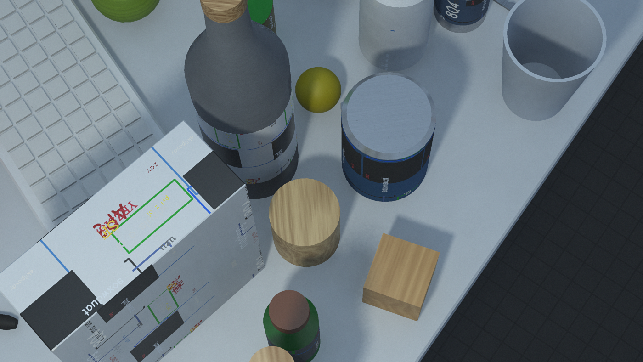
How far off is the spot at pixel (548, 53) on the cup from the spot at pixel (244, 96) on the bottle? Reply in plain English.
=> Roughly 328 millimetres in a straight line.
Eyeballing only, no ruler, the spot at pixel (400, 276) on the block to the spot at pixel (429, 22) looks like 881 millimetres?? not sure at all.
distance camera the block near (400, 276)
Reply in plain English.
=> It's roughly 960 millimetres from the lens.
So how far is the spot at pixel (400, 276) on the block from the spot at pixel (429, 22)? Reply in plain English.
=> 219 millimetres or so.
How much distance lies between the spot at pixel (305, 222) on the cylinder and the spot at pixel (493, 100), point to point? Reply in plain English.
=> The distance is about 217 millimetres.
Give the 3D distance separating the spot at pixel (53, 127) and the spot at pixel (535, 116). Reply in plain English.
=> About 414 millimetres, straight-line.
